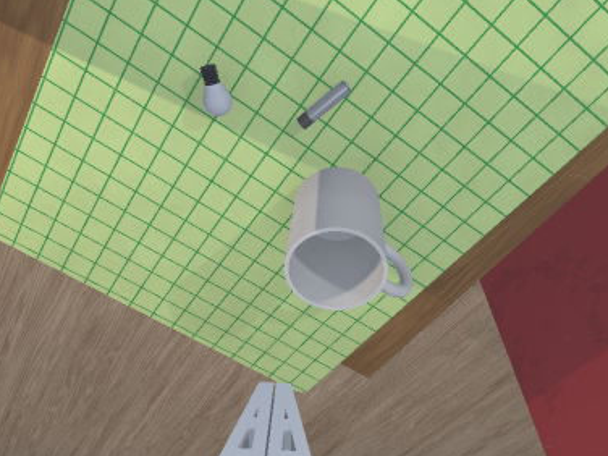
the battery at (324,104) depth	35.2 centimeters
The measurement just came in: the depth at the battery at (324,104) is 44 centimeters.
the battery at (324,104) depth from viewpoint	44 centimeters
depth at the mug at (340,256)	50.3 centimeters
